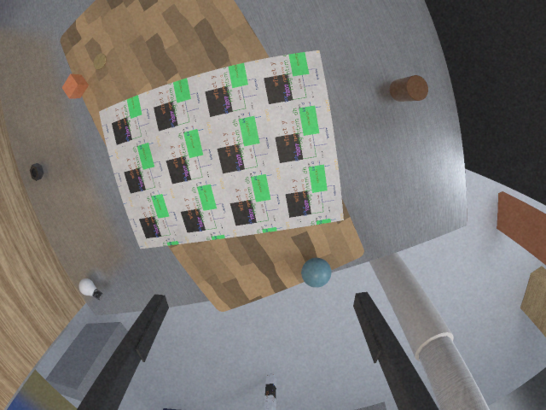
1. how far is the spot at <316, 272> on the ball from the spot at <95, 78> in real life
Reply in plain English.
My estimate is 396 mm.
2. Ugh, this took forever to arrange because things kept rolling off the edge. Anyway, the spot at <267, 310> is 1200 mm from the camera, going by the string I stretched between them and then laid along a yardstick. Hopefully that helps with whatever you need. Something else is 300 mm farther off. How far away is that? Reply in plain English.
That would be 1500 mm.
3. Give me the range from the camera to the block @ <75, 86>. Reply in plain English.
227 mm from the camera.
